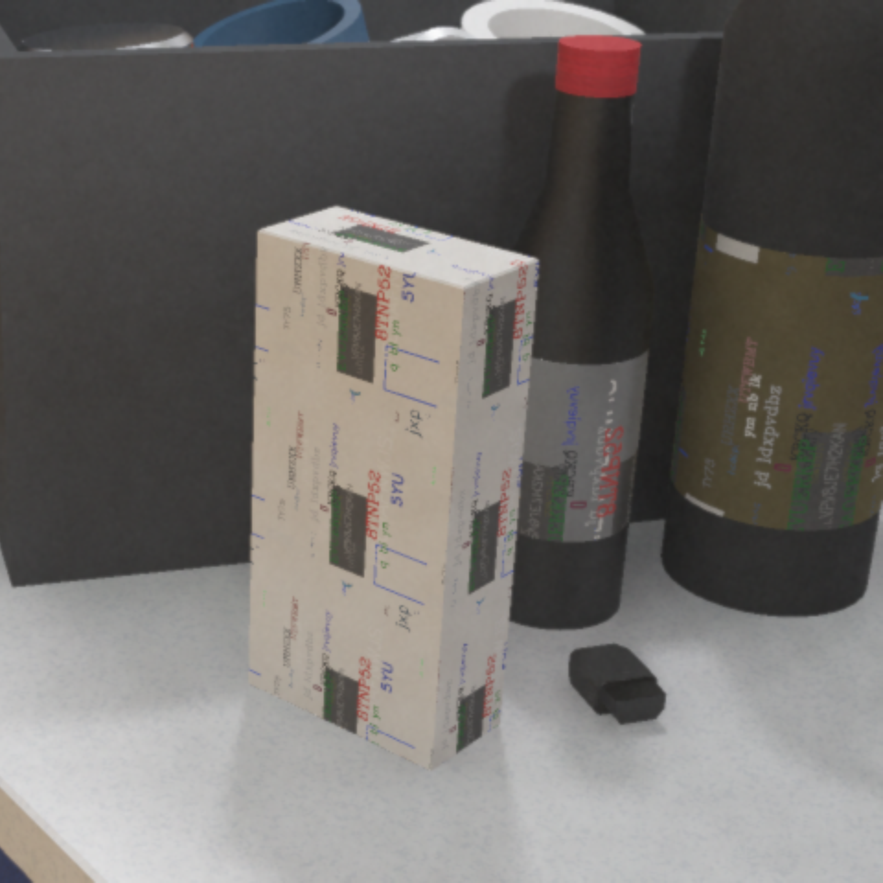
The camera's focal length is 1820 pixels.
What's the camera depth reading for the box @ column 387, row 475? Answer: About 614 mm.
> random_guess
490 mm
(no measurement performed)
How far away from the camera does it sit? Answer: About 614 mm.
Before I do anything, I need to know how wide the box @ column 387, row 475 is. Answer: About 96 mm.
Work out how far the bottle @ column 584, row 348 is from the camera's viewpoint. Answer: About 689 mm.
